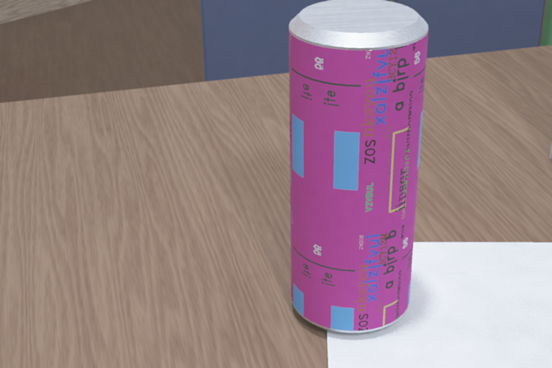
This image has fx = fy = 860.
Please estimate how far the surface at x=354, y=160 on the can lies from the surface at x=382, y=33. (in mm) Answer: 49
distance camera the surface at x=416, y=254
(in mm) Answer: 424
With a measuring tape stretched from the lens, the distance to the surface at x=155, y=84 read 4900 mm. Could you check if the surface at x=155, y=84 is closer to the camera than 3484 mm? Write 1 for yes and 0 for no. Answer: 0
